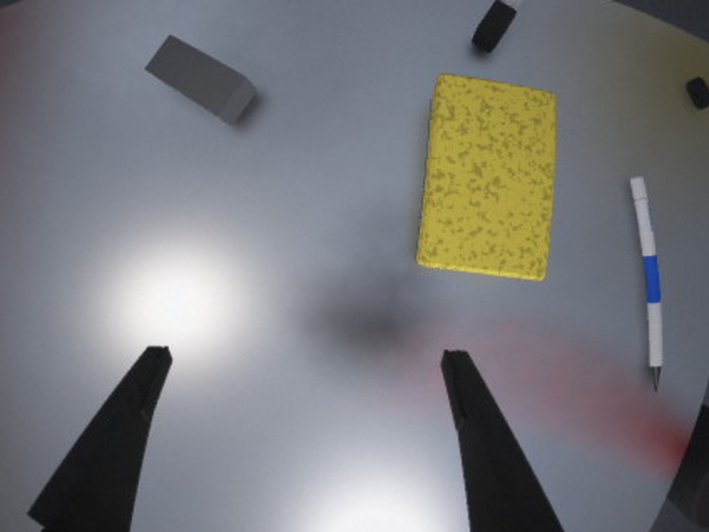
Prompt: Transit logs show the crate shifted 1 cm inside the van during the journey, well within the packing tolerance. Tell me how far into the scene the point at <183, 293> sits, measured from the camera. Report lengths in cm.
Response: 23.7 cm.

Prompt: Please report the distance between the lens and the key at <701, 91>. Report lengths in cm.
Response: 19.8 cm.

